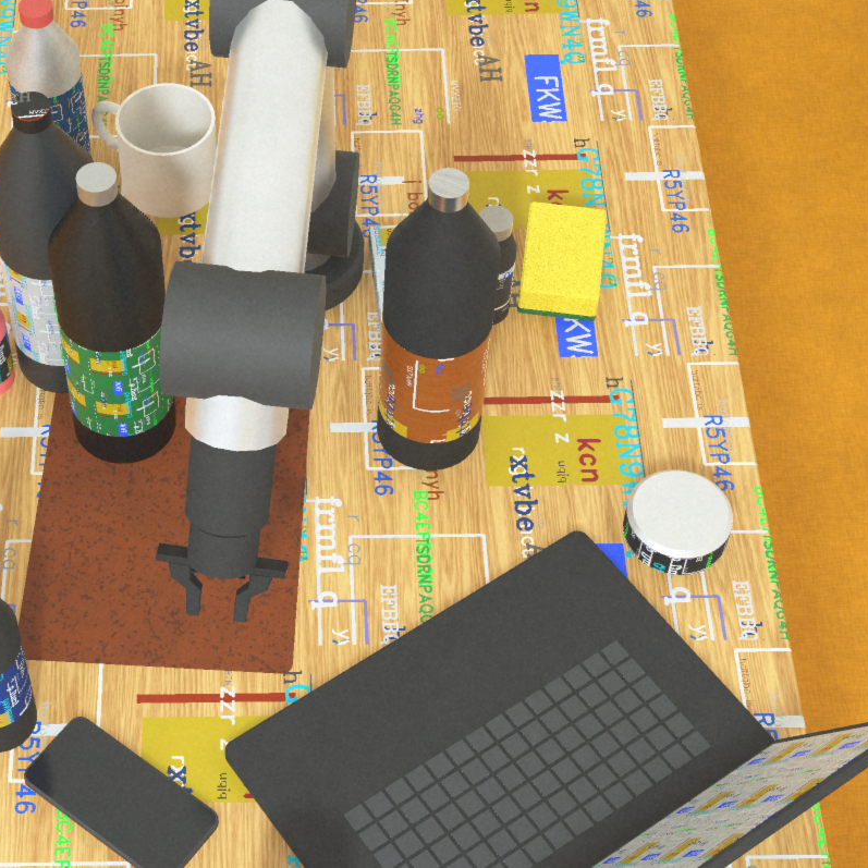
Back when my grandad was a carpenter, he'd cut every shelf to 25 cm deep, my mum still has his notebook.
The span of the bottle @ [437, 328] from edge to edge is 9 cm.
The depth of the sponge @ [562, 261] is 182 cm.
